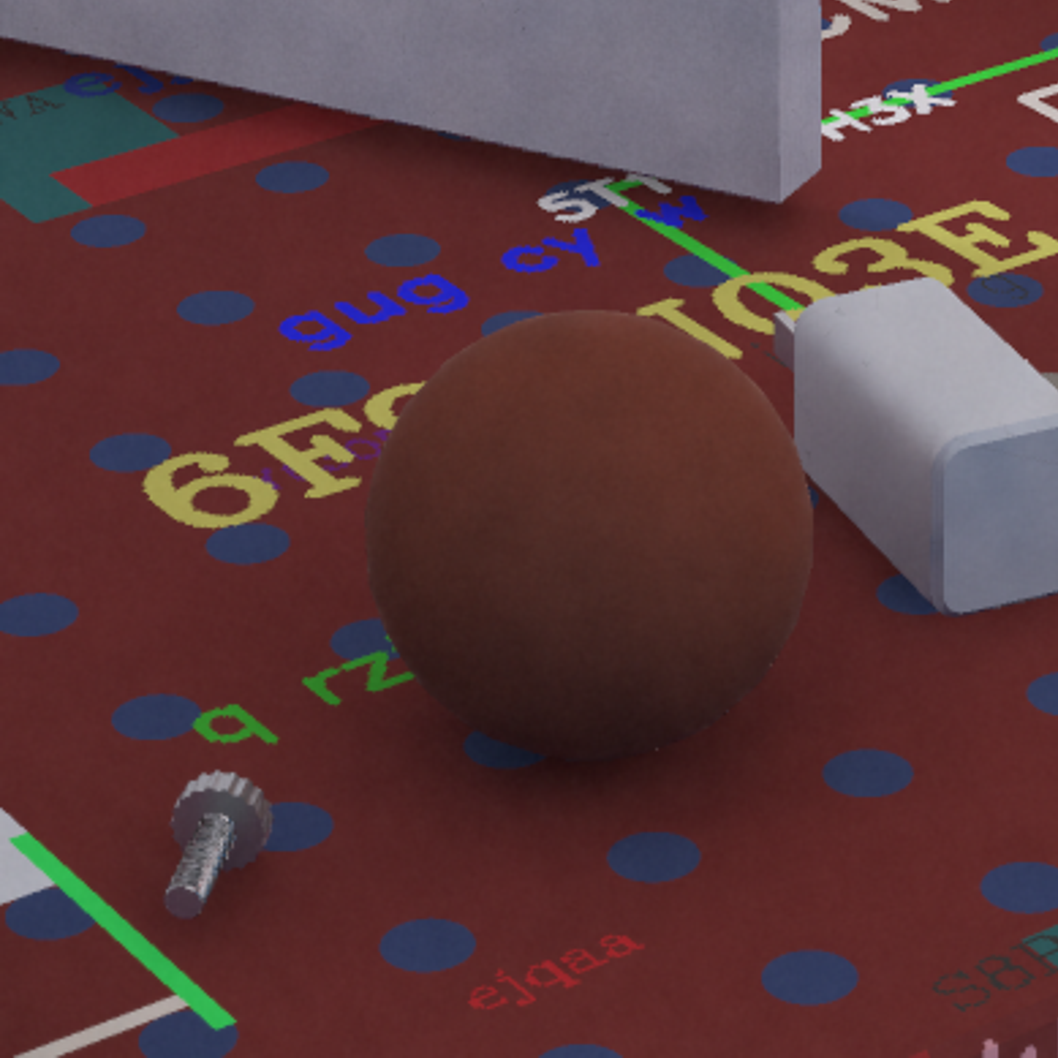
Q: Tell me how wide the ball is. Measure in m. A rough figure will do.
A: about 0.06 metres
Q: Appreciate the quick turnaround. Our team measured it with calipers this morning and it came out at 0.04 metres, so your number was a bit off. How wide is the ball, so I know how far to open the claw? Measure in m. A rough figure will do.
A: 0.04 metres
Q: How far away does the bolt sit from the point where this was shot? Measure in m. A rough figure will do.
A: about 0.45 metres
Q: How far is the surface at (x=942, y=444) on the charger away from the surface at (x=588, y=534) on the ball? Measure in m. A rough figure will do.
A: about 0.05 metres
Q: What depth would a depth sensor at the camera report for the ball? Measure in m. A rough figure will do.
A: about 0.45 metres
